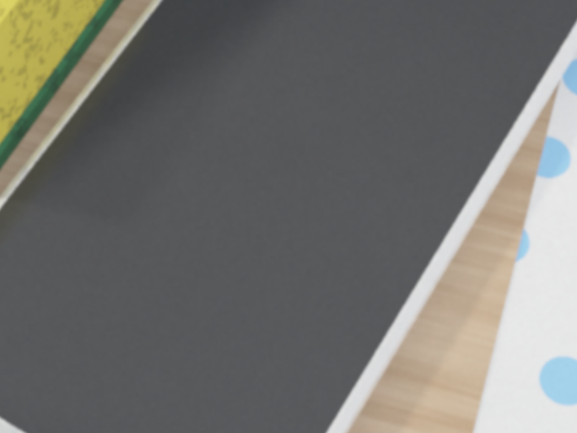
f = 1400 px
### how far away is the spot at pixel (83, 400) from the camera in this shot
Depth: 22.3 cm.

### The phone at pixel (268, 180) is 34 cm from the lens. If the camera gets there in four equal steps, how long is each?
That would be 8.5 cm.

